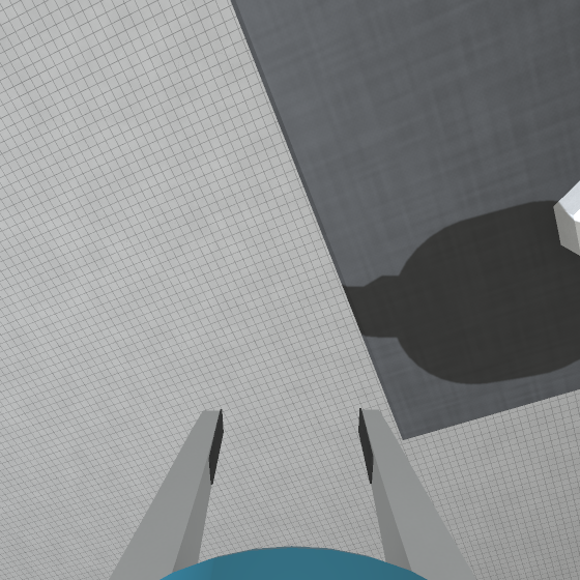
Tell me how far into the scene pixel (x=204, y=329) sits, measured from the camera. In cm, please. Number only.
113
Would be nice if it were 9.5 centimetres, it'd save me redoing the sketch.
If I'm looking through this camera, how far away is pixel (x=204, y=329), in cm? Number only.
113
